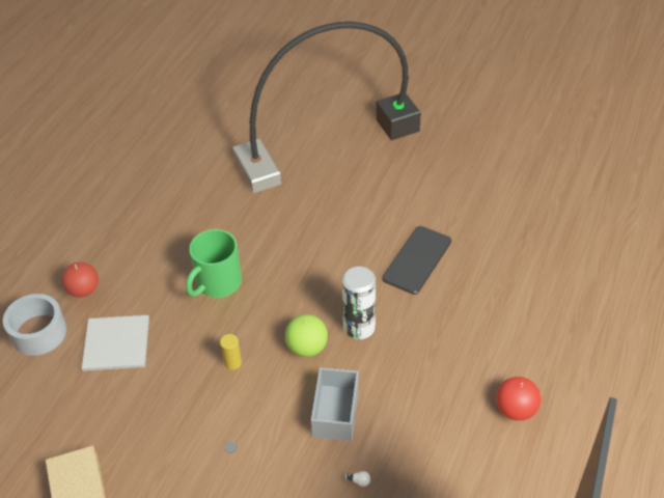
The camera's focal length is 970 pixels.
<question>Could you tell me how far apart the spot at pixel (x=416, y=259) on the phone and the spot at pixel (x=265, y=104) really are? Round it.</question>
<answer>0.5 m</answer>
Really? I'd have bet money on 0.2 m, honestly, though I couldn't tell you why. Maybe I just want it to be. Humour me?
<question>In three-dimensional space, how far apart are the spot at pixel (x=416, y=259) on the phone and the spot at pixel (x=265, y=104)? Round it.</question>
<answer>0.5 m</answer>
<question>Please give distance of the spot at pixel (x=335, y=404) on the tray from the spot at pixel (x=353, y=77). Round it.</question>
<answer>0.8 m</answer>
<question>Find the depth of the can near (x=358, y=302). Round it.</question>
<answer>1.6 m</answer>
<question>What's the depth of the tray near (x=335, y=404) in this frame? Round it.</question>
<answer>1.5 m</answer>
